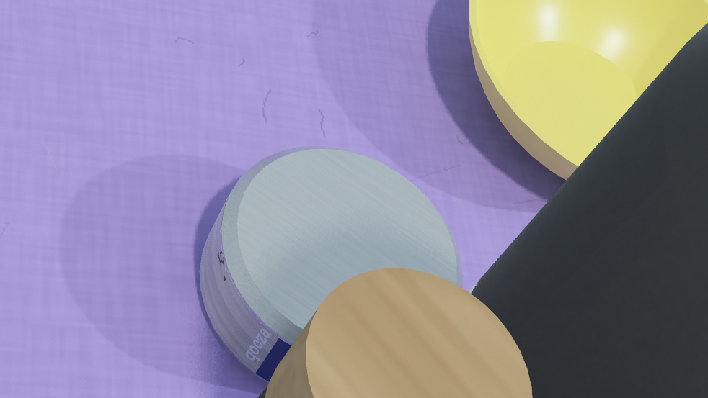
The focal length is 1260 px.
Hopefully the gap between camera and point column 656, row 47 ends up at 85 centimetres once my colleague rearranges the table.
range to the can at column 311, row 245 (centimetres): 41
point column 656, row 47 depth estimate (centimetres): 56
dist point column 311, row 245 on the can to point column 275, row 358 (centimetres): 4
